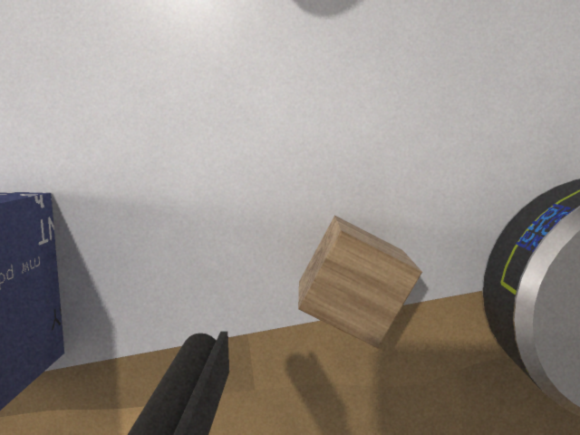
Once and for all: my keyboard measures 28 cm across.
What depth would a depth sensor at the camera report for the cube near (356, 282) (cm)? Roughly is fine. 15
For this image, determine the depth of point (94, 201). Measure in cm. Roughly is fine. 17
